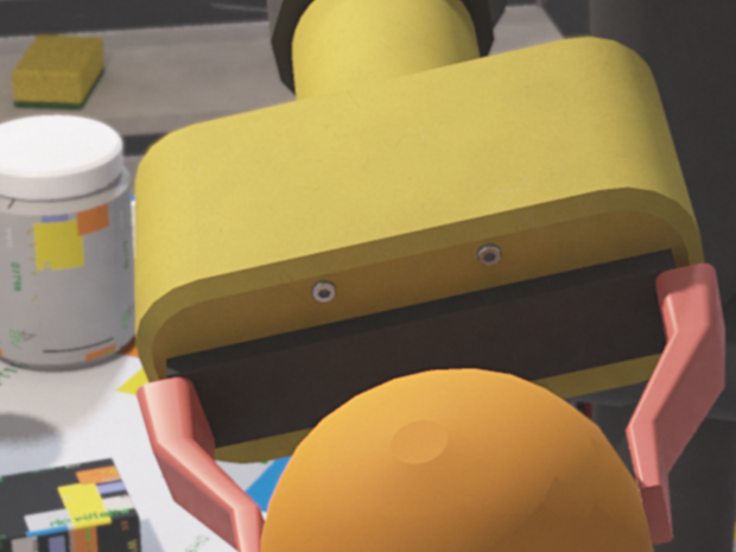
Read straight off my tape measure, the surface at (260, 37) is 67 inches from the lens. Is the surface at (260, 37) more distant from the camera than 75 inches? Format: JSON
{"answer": false}

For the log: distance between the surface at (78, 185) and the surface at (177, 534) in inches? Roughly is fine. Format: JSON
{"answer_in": 6}

